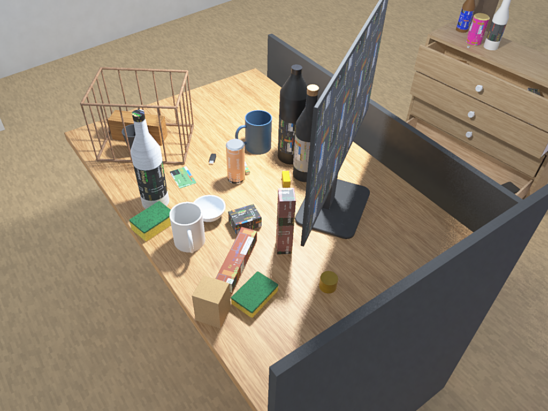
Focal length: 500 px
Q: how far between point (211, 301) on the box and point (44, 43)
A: 2917 millimetres
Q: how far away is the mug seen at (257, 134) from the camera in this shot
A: 1527 millimetres
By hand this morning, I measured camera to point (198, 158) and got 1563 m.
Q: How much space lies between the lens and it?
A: I think there's been a mix-up: it looks like 1563 millimetres, not 1563 m.
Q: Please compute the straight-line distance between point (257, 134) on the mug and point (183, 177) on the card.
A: 261 millimetres
